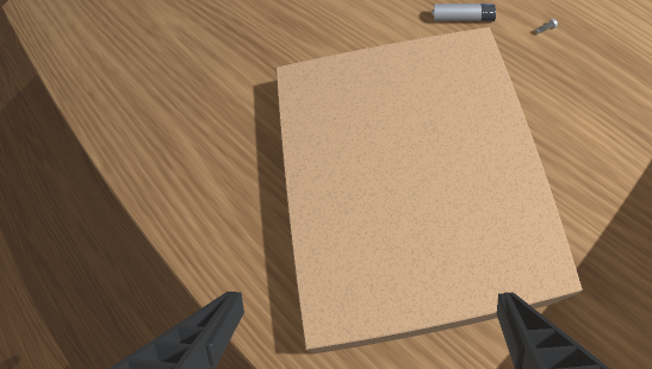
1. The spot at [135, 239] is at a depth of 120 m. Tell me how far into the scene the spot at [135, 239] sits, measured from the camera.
That 120 m doesn't fit this picture. I'd estimate 115.1 centimetres.
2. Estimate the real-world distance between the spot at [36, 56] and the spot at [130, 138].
That's roughly 20 centimetres.
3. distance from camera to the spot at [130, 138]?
Around 39.4 centimetres.
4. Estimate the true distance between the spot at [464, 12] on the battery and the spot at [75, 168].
That's roughly 122.2 centimetres.
